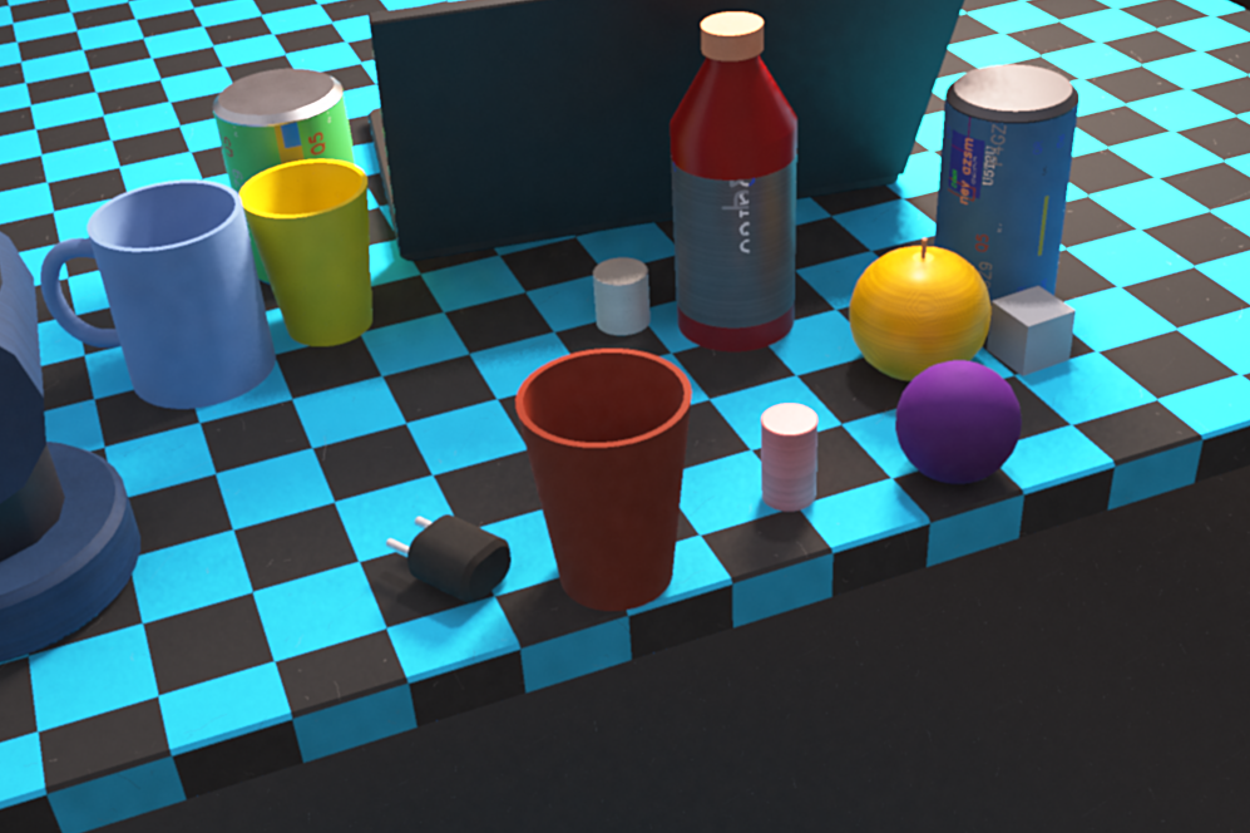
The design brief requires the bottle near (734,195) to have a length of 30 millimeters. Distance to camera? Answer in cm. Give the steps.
Physical size ≈ 17.4 cm
Edges: (733, 13), (733, 350)
Apparent size = 350 - 13 = 337 px
Focal length ≈ 1550 px
Depth = focal length * physical size / apparent size = 1550 * 17.4 / 337 = 80.0 cm
